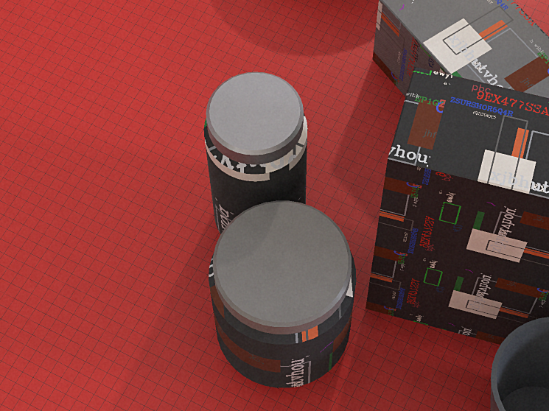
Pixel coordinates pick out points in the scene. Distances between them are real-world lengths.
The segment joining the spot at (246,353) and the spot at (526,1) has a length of 36 cm.
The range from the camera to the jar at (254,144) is 66.8 cm.
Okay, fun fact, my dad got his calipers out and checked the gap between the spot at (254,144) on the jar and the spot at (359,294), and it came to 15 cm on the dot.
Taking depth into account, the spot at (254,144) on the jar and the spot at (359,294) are 15 cm apart.
